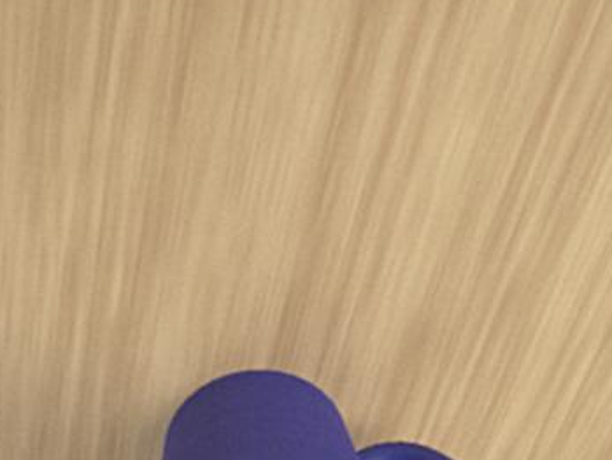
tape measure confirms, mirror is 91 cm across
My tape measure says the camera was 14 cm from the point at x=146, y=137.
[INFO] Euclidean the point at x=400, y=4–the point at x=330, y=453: 12 cm
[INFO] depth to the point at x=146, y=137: 14 cm
